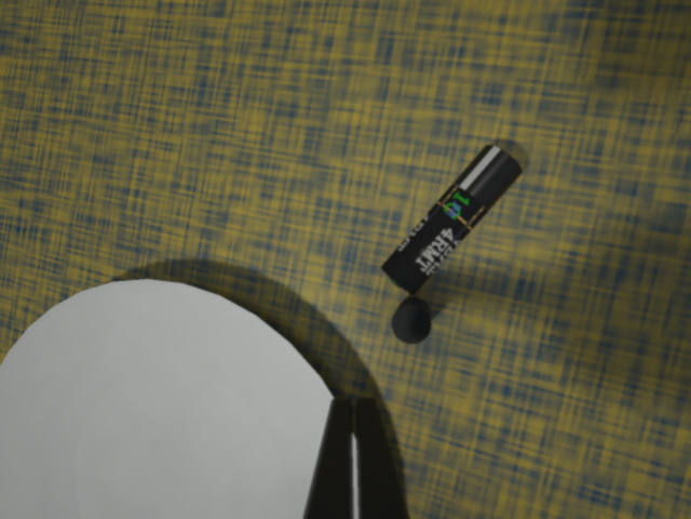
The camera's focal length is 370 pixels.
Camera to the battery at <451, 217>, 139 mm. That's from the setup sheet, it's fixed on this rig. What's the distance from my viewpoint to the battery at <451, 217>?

139 mm

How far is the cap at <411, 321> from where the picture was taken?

approx. 135 mm

